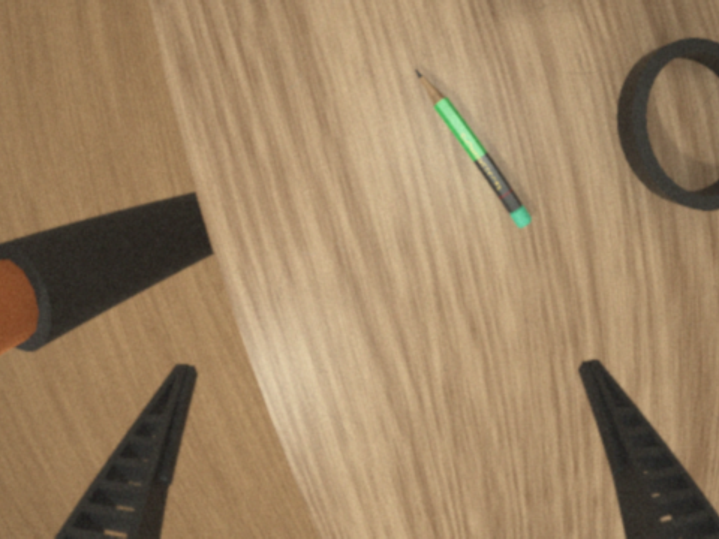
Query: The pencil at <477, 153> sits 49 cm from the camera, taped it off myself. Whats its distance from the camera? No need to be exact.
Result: 49 cm
